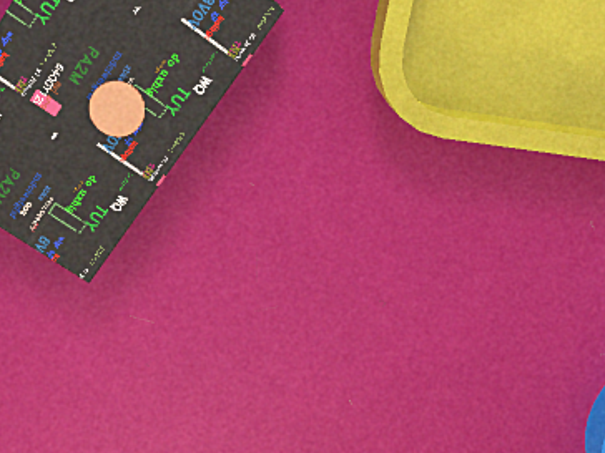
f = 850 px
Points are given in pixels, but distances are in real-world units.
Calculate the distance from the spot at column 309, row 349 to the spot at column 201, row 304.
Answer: 5 centimeters.
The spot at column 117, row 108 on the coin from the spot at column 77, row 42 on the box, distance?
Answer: 2.6 centimeters.
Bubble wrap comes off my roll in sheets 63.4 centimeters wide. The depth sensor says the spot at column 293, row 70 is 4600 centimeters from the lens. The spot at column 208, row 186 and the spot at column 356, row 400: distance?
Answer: 11.5 centimeters.
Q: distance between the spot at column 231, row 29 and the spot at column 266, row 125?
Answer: 4.6 centimeters.
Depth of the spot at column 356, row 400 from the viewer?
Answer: 36.7 centimeters.
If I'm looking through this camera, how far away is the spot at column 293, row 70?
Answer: Roughly 31.8 centimeters. The 4600 centimeters figure must have the wrong number or unit.
